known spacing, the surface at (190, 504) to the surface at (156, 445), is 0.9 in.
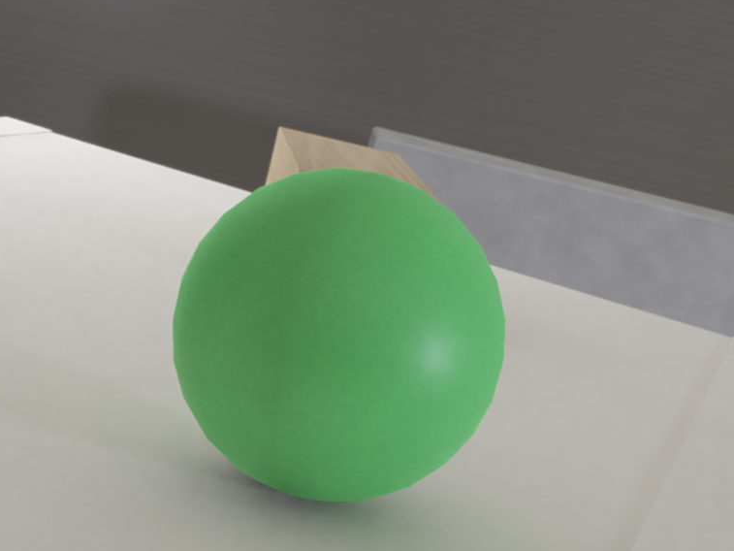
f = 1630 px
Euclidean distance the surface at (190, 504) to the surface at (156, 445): 0.9 in.
